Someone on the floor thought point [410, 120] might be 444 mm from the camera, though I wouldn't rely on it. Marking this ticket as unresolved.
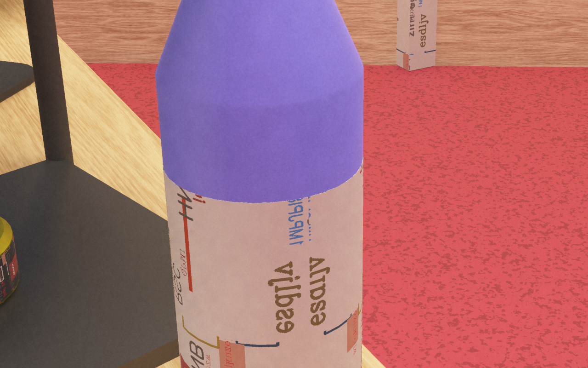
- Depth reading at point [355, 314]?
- Point [355, 314] sits 402 mm from the camera.
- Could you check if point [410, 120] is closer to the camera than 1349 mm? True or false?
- False.
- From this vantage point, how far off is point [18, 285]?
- Relative to the camera, point [18, 285] sits at a depth of 576 mm.
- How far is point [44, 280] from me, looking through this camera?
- Relative to the camera, point [44, 280] sits at a depth of 581 mm.
